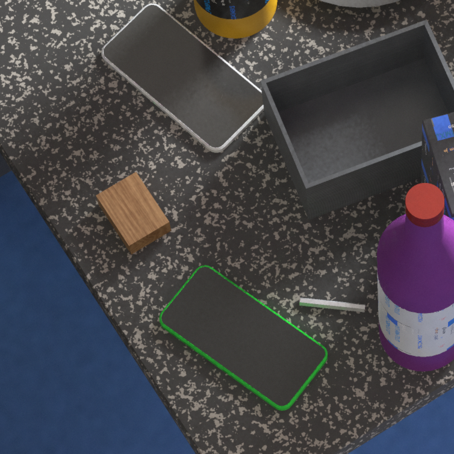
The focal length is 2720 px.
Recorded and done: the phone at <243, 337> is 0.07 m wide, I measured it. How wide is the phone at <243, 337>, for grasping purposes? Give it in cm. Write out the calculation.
True size ≈ 7.0 cm (from the question)
No estimate is needed, so the answer is 7.0 cm.
